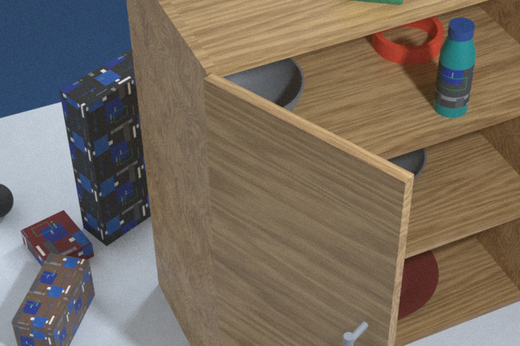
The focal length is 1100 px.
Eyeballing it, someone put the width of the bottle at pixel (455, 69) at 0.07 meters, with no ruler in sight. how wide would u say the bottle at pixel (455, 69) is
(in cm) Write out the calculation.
Distance from the camera ~ 129.2 cm
Edge pixels: (438, 65), (473, 70)
Span in the image = sqrt((473 - 438)**2 + (70 - 65)**2) = 35 px
True span = distance from the camera * span in the image / focal length = 129.2 * 35 / 1100 = 4.1 cm
